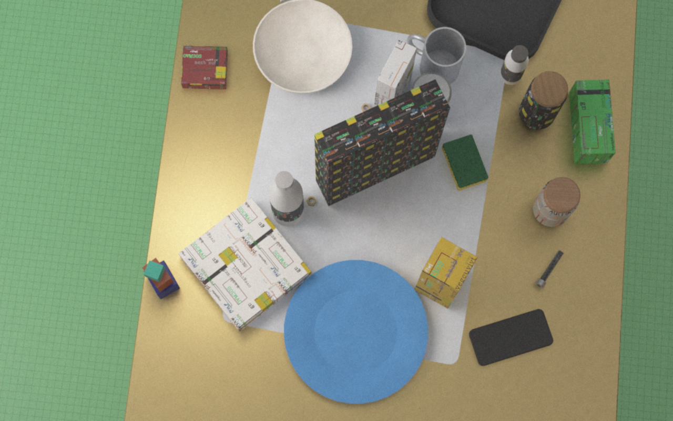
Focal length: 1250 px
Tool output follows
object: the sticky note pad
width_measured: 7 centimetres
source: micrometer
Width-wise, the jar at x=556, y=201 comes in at 7 centimetres.
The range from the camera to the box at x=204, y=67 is 236 centimetres.
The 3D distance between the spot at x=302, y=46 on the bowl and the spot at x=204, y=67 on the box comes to 19 centimetres.
